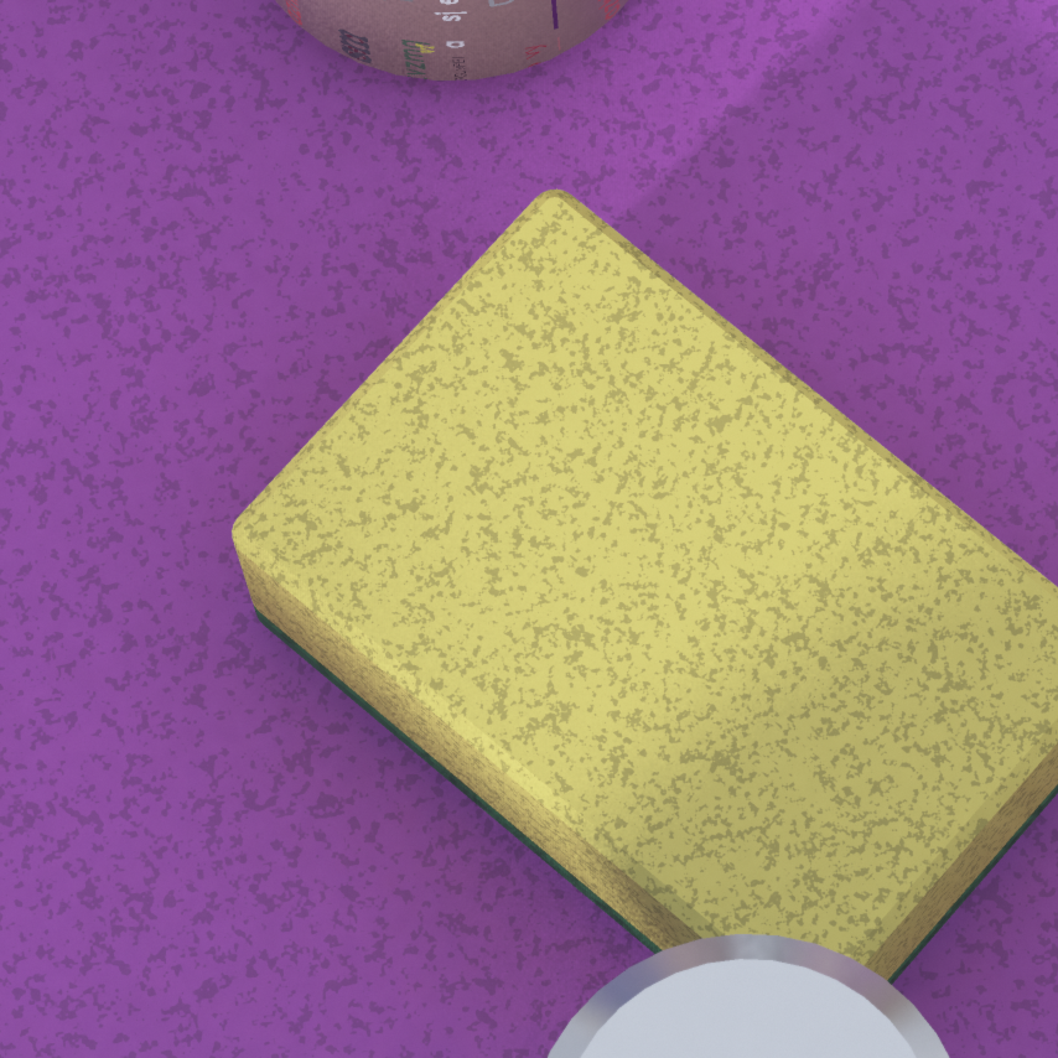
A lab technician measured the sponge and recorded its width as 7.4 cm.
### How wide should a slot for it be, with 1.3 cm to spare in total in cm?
8.7 cm

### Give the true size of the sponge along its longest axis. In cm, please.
10.7 cm

